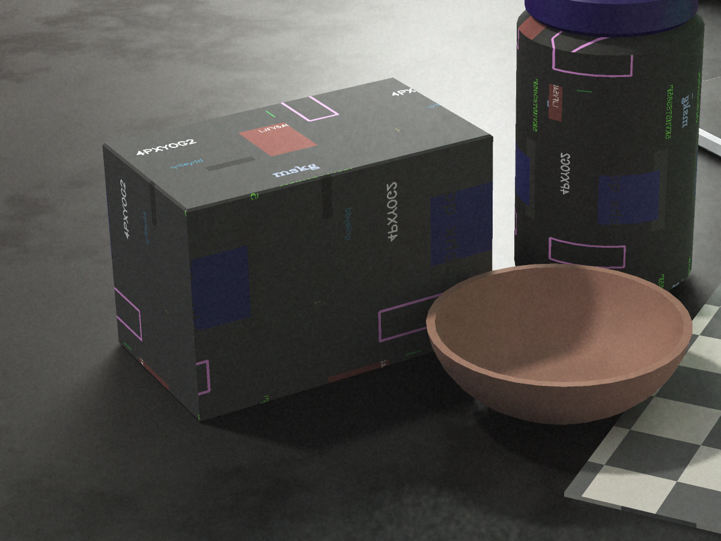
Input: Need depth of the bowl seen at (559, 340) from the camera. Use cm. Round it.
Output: 74 centimeters
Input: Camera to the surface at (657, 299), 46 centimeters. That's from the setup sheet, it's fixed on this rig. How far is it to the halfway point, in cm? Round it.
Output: 23 centimeters
